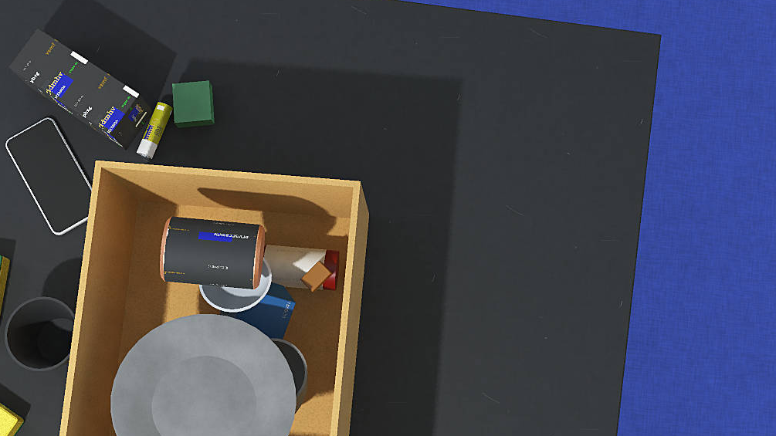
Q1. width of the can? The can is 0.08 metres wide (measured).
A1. 0.08 metres

